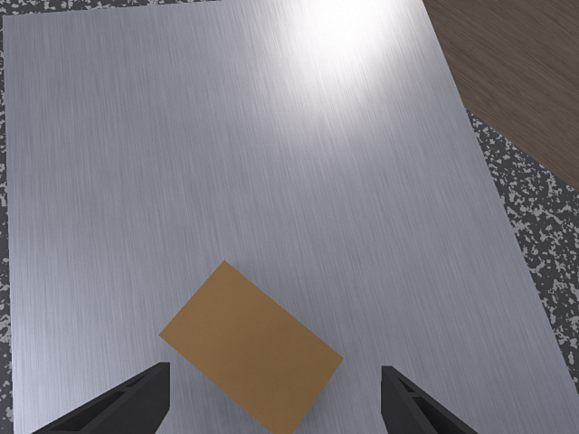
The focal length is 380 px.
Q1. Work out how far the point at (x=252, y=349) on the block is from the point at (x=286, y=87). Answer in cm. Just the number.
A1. 15.6

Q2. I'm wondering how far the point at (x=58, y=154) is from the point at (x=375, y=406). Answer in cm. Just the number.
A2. 21.1

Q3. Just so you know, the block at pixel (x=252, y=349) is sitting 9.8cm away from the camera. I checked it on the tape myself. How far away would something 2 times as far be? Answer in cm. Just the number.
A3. 19.6

